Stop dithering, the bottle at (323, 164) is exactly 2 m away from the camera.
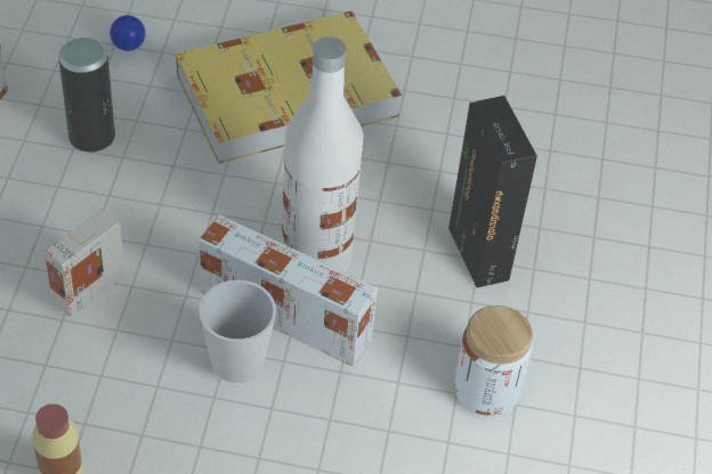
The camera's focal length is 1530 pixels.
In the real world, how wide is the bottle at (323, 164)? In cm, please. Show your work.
Depth = 200.0 cm (your figure)
Endpoints: (284, 151), (361, 155)
Size in pixels = √((361 - 284)² + (155 - 151)²) = 77 px
True size = depth · size in pixels / focal length = 200.0 · 77 / 1530 = 10.1 cm
